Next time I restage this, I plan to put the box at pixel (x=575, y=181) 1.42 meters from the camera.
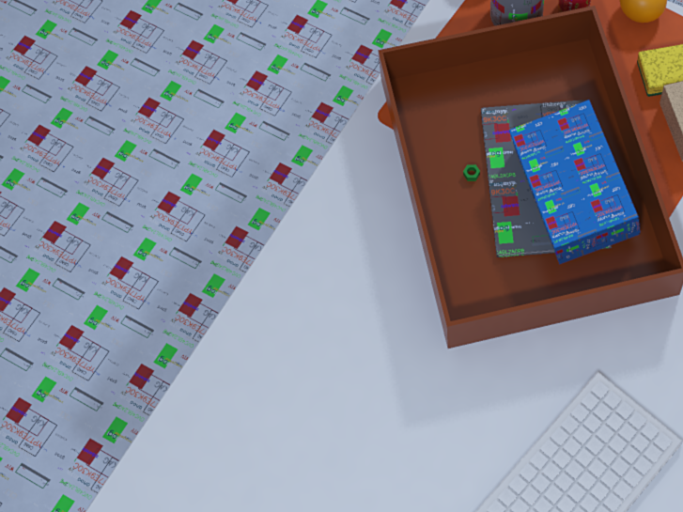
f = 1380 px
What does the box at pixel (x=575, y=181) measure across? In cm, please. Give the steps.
Distance ≈ 172.8 cm
Opposite edges: (533, 197), (617, 165)
Size in the image = √((617 - 533)² + (197 - 165)²) = 90 px
Real size = distance · size in the image / focal length = 172.8 · 90 / 1380 = 11.3 cm
